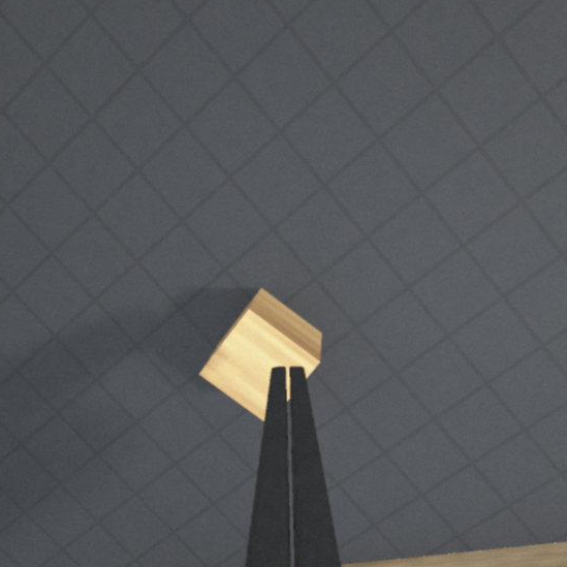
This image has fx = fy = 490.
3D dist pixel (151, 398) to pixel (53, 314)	46 mm
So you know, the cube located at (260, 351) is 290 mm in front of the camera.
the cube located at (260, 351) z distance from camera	290 mm
